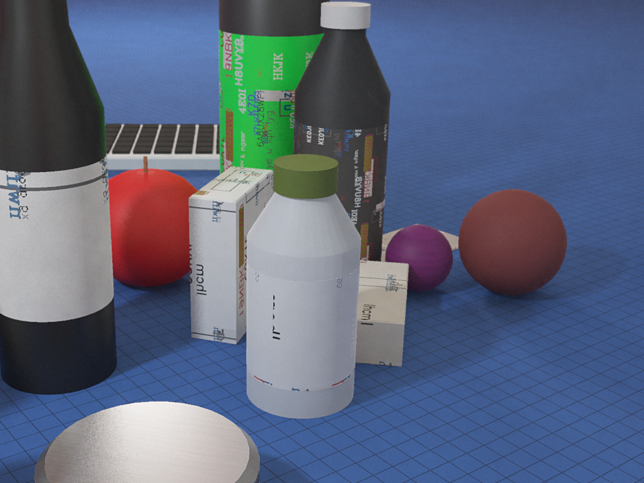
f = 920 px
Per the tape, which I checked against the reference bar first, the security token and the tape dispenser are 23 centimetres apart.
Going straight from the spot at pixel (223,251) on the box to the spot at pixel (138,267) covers 8.3 centimetres.
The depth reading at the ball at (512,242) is 55.5 centimetres.
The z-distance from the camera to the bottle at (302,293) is 41.9 centimetres.
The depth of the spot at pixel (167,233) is 55 centimetres.
